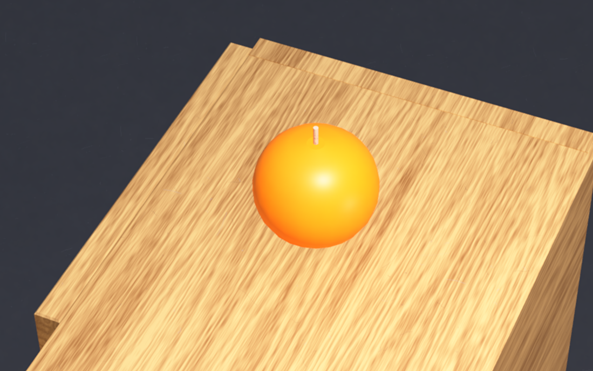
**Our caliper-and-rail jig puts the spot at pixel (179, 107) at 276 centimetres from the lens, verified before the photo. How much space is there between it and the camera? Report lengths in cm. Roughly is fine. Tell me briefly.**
Depth: 276 centimetres.

